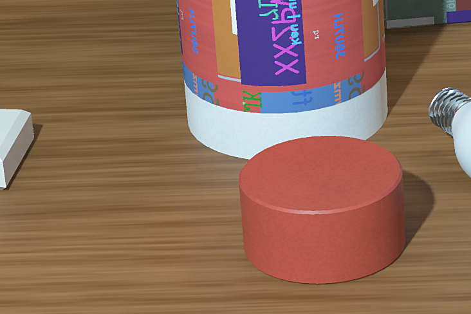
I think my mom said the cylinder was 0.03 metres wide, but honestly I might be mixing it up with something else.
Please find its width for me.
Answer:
about 0.042 metres
